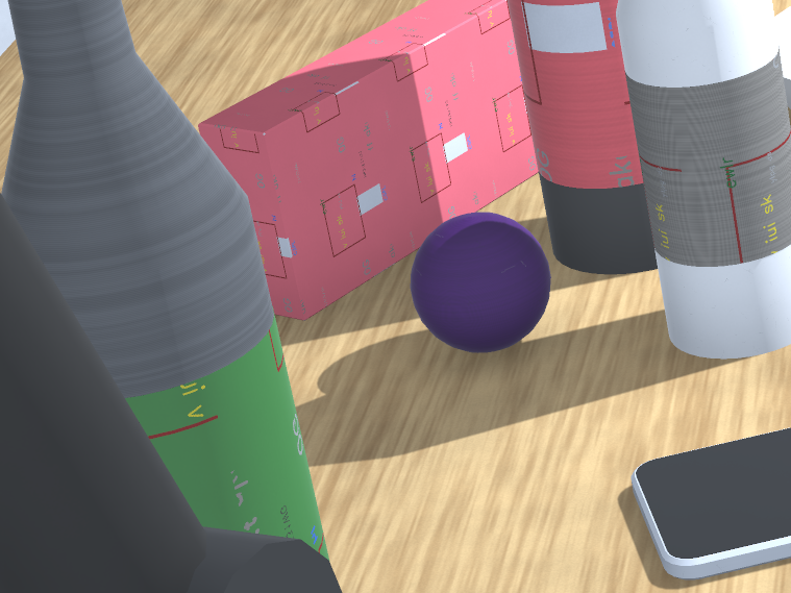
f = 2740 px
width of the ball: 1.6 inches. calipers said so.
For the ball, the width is 1.6 inches.
